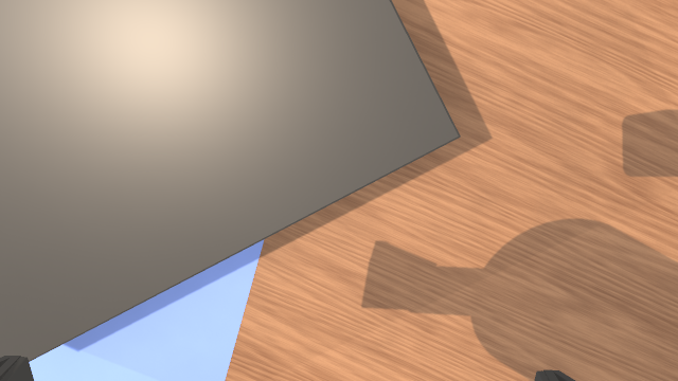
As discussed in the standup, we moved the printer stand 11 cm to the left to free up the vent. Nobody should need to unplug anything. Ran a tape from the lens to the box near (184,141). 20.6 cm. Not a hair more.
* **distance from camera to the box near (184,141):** 20.6 cm
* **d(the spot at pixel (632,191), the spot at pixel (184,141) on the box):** 21 cm
